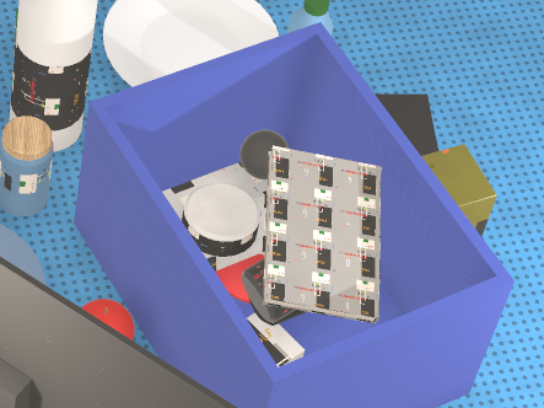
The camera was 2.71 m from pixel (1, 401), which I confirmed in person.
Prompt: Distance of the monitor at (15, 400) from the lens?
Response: 2.69 m

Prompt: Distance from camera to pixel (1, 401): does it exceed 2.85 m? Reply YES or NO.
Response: NO

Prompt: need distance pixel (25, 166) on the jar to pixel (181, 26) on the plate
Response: 0.5 m

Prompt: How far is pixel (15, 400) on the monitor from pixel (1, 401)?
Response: 0.03 m

